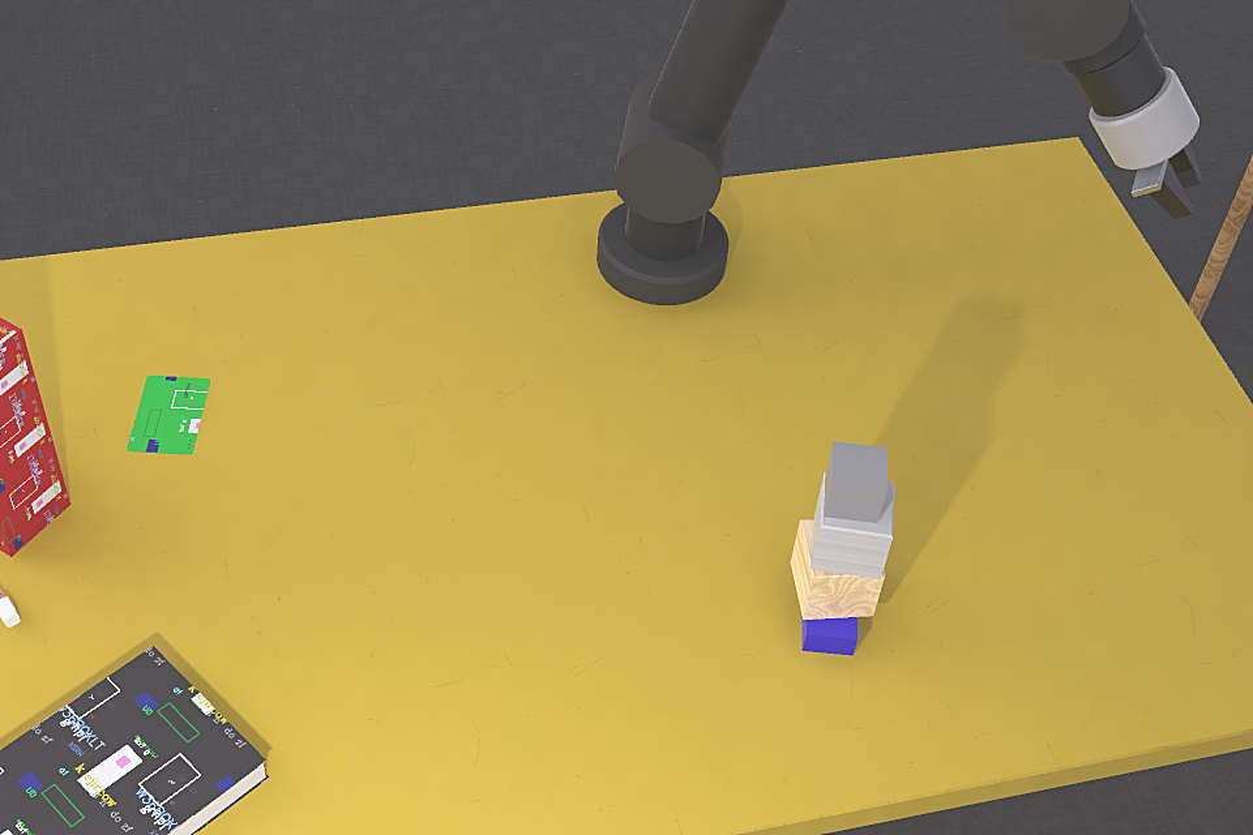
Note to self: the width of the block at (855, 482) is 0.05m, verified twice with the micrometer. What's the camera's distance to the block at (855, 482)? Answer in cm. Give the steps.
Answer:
Real size ≈ 5.0 cm, as given
Edges: (825, 478), (887, 485)
Size in the image = √((887 - 825)² + (485 - 478)²) = 62 px
Focal length ≈ 1720 px
Distance from the camera = focal length × real size / size in the image = 1720 × 5.0 / 62 = 138.7 cm
